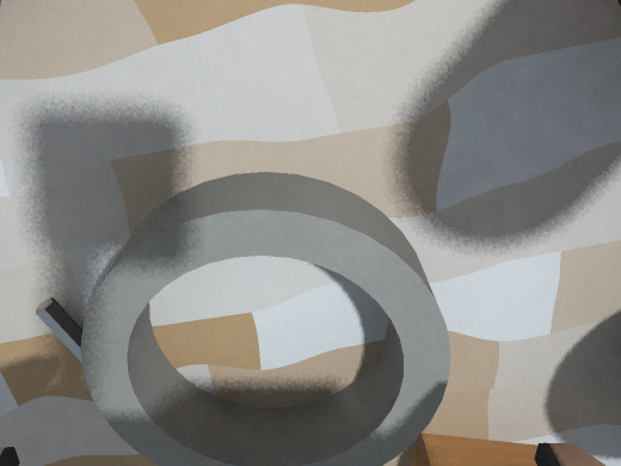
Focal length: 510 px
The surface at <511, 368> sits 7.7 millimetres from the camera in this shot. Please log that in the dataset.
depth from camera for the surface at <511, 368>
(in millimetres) Roughly 175 millimetres. The 7.7 millimetres figure must have the wrong number or unit.
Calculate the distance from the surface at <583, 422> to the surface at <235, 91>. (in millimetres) 165 millimetres
